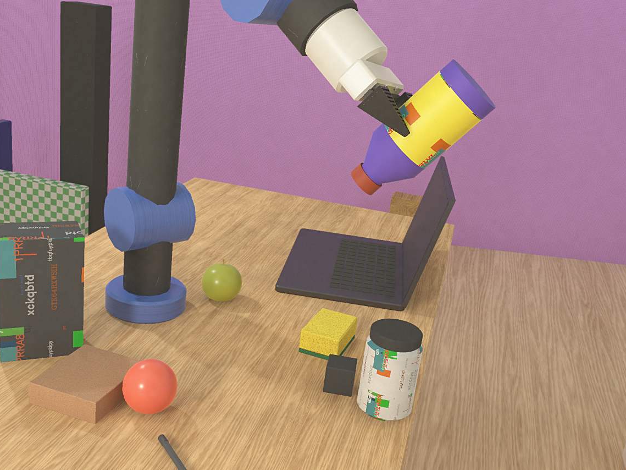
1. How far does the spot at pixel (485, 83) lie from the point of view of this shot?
398.2 cm
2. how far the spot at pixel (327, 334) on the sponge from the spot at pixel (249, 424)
20.8 cm
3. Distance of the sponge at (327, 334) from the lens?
101 cm
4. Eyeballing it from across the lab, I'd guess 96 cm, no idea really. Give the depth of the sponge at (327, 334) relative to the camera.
101 cm
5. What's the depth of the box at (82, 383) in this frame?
83.3 cm
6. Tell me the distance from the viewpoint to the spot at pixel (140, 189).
100.6 cm
